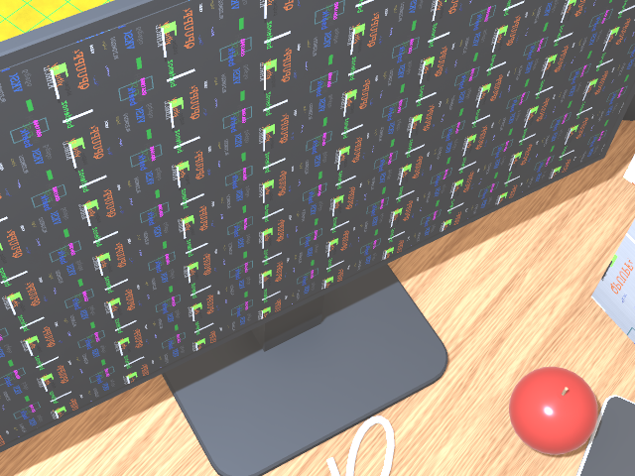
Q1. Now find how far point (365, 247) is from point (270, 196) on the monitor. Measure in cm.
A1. Somewhere around 15.2 cm.

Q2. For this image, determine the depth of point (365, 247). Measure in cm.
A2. Estimated at 79.7 cm.

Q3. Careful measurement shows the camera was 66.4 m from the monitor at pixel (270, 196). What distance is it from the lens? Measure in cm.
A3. That 66.4 m doesn't fit this picture. I'd estimate 66.4 cm.

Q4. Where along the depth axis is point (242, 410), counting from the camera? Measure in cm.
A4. Its depth is about 84.9 cm.

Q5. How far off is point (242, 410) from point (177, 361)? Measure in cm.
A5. I get 9.4 cm.

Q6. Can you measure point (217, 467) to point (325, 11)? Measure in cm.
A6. approx 41.5 cm

